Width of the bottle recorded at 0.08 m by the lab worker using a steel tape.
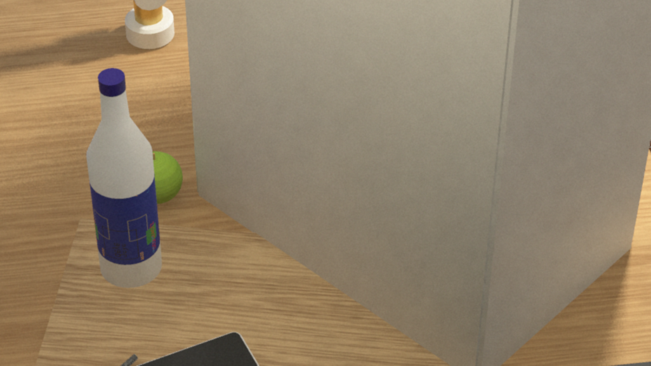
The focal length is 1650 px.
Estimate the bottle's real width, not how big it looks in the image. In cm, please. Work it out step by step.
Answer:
Actual size = 8.0 cm (given)
Answer: 8.0 cm
